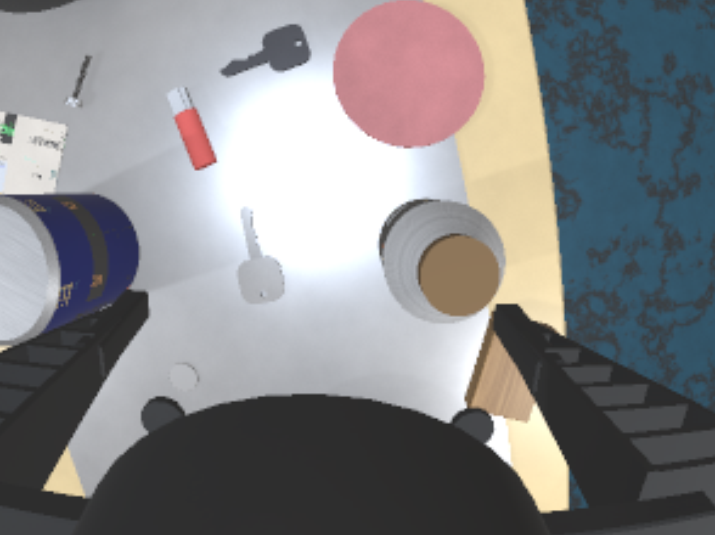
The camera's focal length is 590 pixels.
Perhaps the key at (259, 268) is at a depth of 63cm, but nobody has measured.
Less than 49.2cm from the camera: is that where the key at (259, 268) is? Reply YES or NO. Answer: YES.
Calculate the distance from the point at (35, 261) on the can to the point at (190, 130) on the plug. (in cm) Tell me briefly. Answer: ~12.7cm
